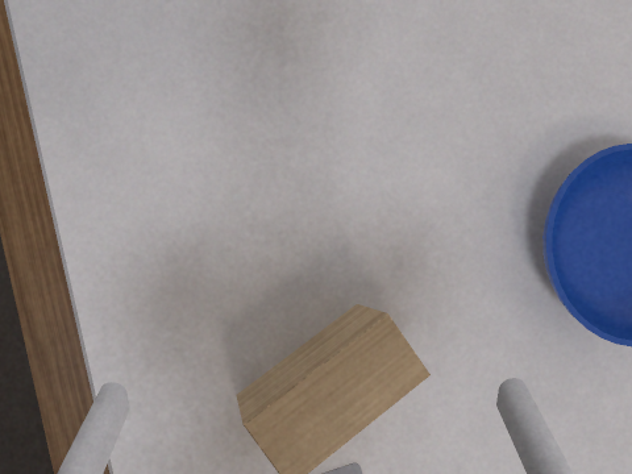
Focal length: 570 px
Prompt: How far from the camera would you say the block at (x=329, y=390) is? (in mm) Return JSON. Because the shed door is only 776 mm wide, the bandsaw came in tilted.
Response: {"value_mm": 227}

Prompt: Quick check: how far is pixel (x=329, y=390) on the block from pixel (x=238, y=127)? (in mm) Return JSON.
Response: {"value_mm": 130}

